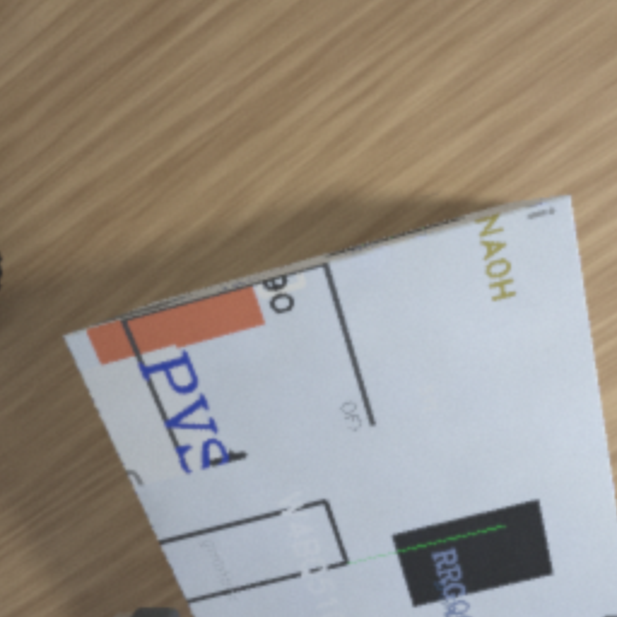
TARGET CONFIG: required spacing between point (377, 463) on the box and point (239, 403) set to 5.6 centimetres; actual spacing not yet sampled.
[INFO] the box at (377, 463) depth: 18.8 centimetres
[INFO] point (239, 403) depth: 19 centimetres
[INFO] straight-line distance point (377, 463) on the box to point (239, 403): 4.8 centimetres
